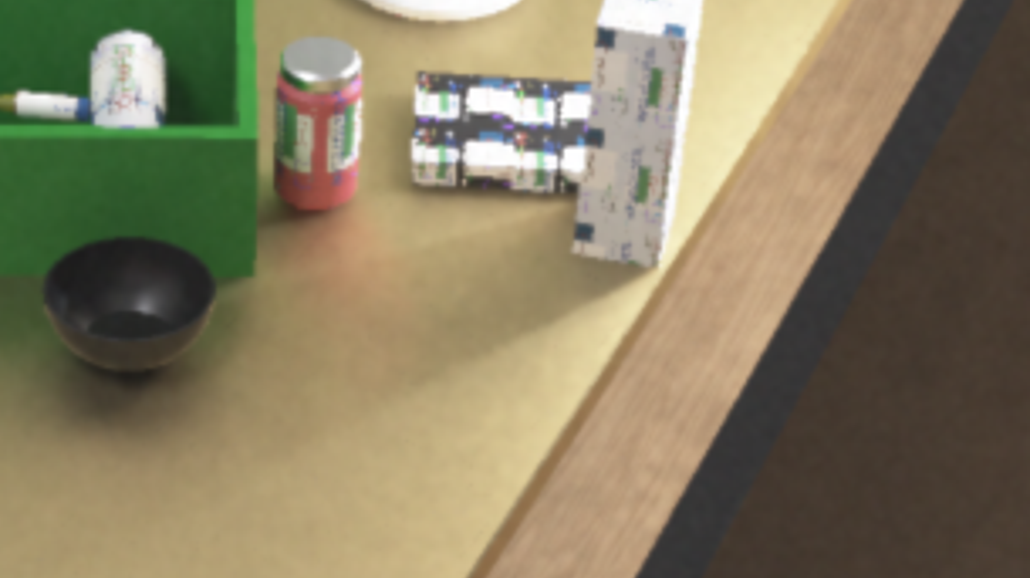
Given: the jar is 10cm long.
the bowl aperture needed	9cm
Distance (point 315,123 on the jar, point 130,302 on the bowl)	15cm
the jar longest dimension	10cm
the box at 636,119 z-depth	158cm
